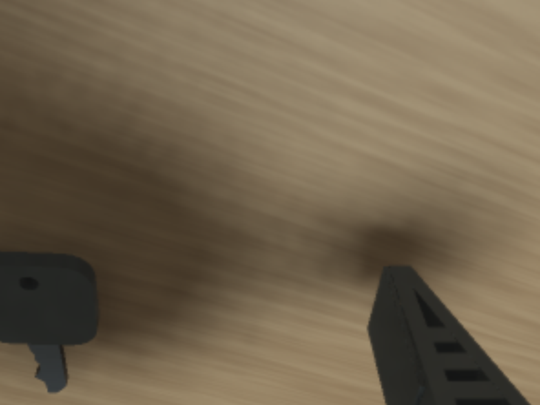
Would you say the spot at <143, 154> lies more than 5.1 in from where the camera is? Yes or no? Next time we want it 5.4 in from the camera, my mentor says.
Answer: No.
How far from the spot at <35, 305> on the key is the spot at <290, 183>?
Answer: The distance is about 2.3 in.
